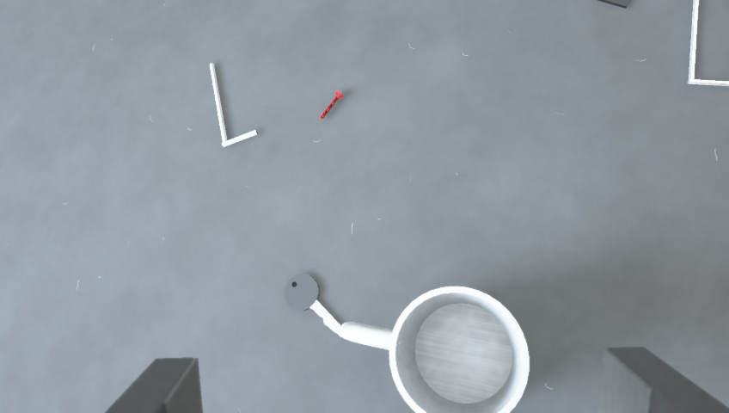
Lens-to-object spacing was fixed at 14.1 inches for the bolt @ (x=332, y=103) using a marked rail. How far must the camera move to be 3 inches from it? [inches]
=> 11.1 inches
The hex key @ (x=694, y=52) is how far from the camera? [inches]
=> About 11.8 inches
